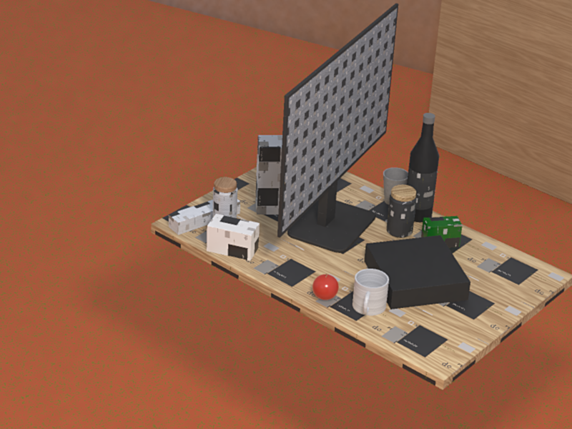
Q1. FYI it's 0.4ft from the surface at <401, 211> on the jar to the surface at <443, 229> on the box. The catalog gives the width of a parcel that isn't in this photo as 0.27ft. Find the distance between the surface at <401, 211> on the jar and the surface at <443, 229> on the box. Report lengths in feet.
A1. 0.4

